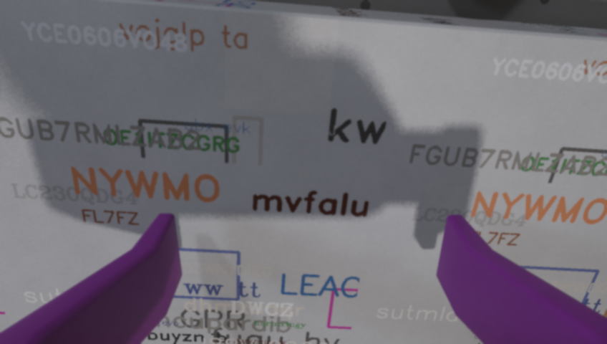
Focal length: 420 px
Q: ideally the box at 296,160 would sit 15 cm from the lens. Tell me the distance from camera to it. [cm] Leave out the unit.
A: 12.7
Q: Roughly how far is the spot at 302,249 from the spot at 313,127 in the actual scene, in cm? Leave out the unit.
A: 4.3
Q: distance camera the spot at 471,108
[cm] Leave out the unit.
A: 12.1
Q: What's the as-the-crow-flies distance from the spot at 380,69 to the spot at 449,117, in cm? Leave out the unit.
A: 2.5
